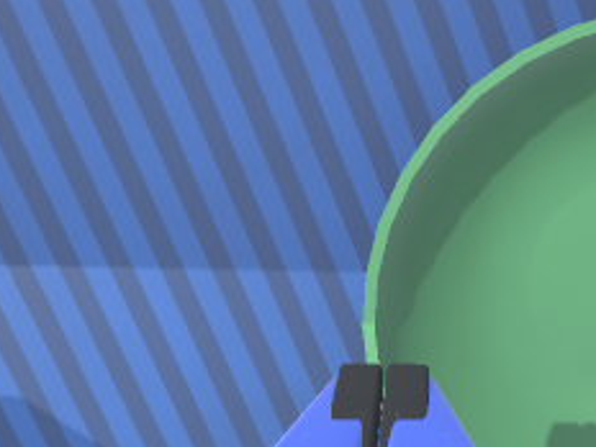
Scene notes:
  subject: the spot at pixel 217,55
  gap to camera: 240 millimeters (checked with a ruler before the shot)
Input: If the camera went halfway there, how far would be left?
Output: 120 millimeters
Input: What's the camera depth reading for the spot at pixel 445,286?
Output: approximately 227 millimeters
